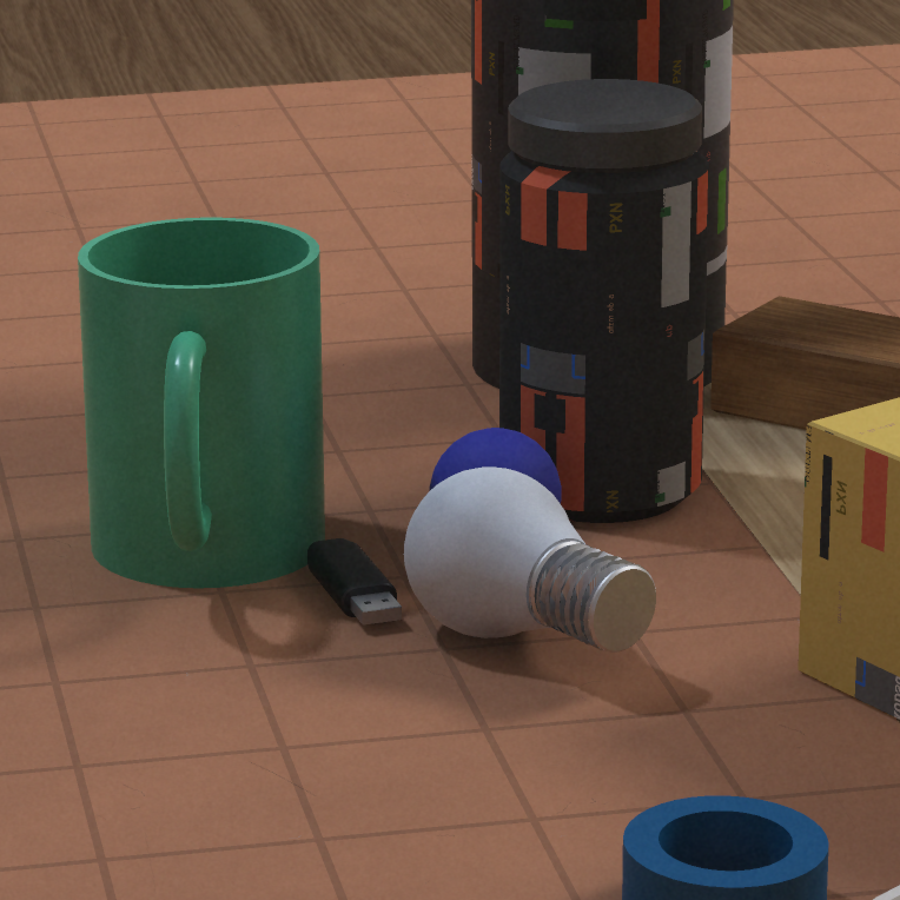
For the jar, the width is 63 mm.
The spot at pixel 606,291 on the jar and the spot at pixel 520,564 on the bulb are 119 mm apart.
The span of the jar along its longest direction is 137 mm.
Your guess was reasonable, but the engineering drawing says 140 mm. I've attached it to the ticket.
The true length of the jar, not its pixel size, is 140 mm.
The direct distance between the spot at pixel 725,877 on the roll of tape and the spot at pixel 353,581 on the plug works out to 230 mm.
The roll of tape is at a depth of 830 mm.
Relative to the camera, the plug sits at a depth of 1034 mm.
